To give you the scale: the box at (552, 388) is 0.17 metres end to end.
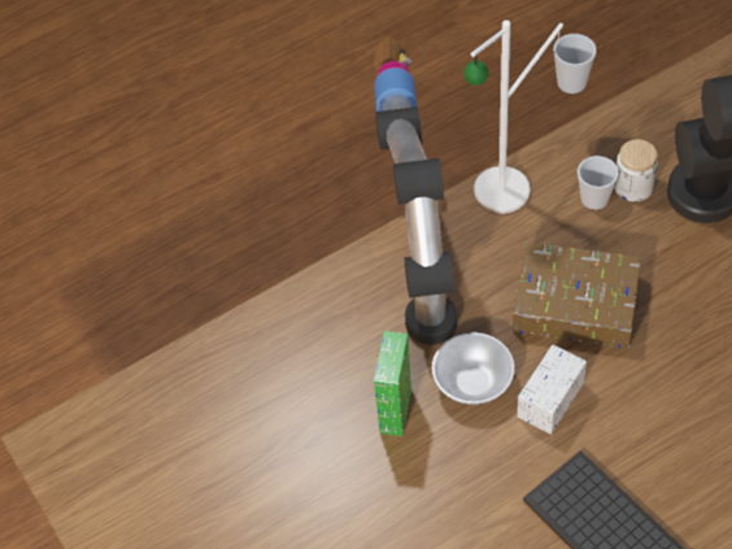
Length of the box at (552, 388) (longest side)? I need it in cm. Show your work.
True size ≈ 17.0 cm, as given
No estimate is needed, so the answer is 17.0 cm.
